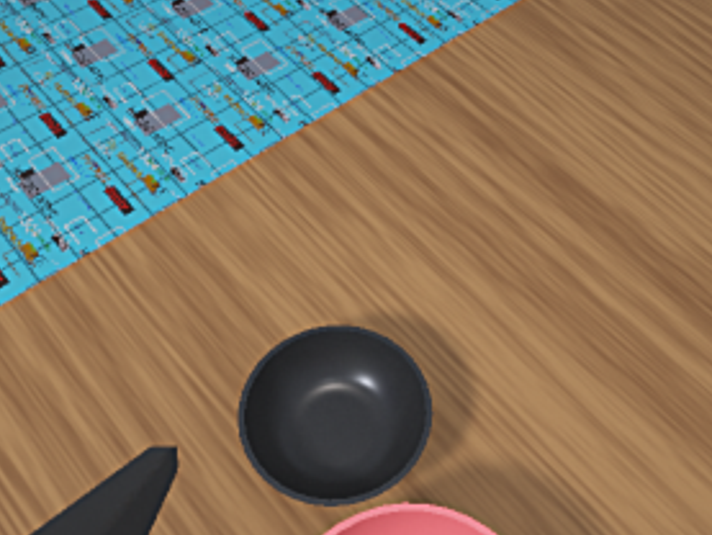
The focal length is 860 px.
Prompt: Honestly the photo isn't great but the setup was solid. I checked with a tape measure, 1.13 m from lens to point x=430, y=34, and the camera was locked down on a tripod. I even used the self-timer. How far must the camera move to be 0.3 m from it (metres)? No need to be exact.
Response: That would be 0.83 m.

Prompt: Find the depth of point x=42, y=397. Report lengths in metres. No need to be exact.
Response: The camera is 0.33 m from point x=42, y=397.

